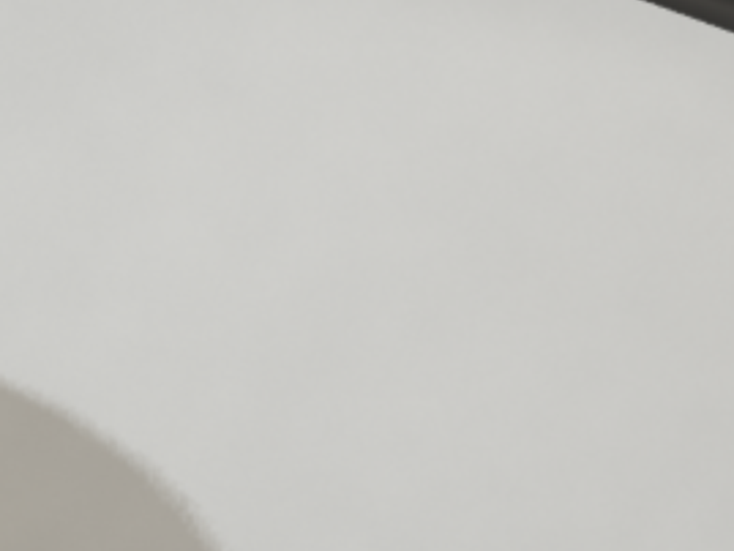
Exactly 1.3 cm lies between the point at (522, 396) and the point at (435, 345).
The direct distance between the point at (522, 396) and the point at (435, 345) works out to 1.3 cm.
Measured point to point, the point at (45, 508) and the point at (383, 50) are 7.5 cm apart.
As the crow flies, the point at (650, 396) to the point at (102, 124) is 7.6 cm.
